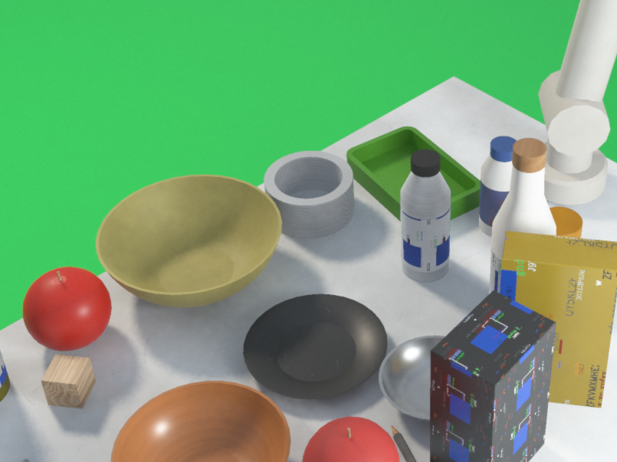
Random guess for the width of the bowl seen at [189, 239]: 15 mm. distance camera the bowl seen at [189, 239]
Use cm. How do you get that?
Actual span ≈ 18.6 cm
Endpoints: (96, 241), (278, 241)
Span in pixels = 278 − 96 = 182 px
Focal length ≈ 1150 px
Distance = focal length × actual span ÷ span in pixels = 1150 × 18.6 ÷ 182 = 117.5 cm
